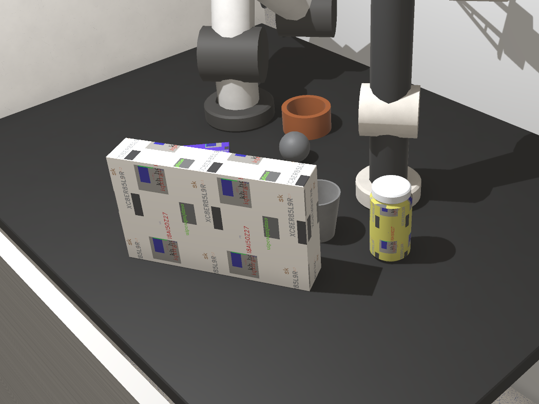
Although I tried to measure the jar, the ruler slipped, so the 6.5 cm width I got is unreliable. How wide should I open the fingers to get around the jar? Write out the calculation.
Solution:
Distance ≈ 109.3 cm
Edge pixels: (369, 218), (411, 218)
Size in pixels = 411 − 369 = 42 px
Focal length ≈ 750 px
Actual size = distance × size in pixels ÷ focal length = 109.3 × 42 ÷ 750 = 6.1 cm
